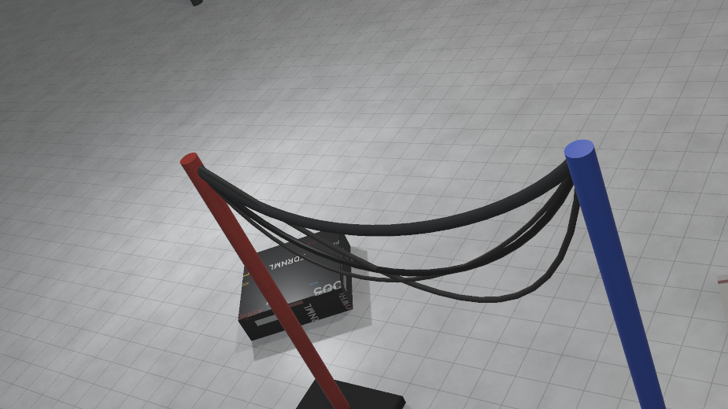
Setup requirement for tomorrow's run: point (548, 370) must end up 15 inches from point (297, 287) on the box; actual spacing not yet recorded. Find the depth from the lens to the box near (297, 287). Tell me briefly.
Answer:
42 inches or so.
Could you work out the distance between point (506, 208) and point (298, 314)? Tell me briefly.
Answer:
I get 22 inches.
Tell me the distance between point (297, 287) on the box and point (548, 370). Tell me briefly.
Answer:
Straight line: 13 inches.
